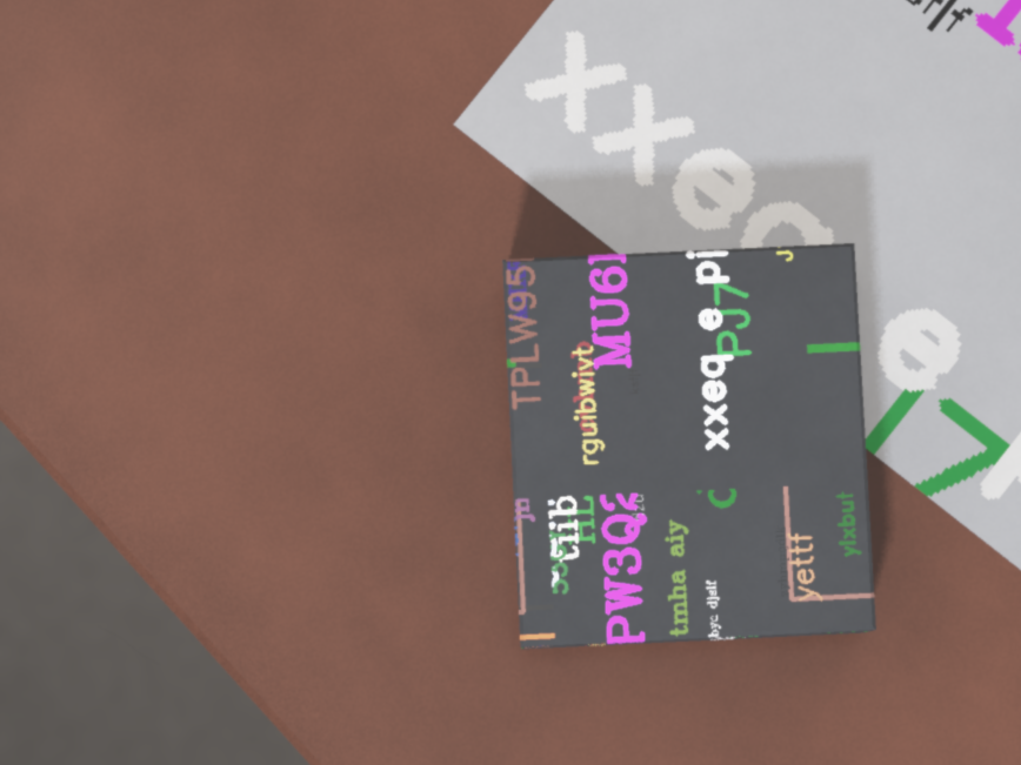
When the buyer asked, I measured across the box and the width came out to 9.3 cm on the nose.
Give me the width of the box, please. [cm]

9.3 cm

